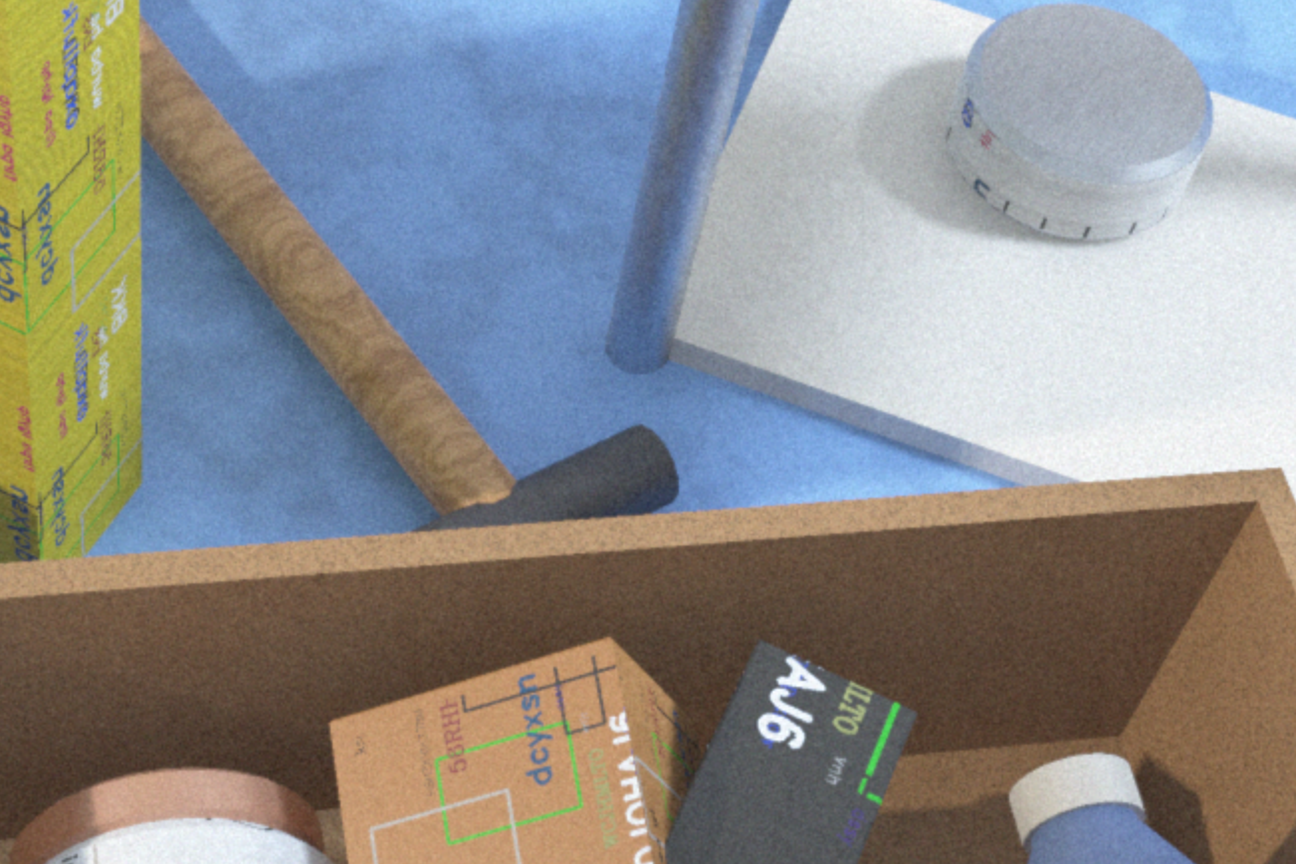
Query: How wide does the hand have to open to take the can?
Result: 83 mm.
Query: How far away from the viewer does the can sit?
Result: 863 mm.
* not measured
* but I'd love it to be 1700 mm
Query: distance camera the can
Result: 863 mm.
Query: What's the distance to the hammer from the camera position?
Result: 808 mm.
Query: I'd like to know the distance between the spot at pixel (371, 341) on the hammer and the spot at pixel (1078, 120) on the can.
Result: 252 mm.
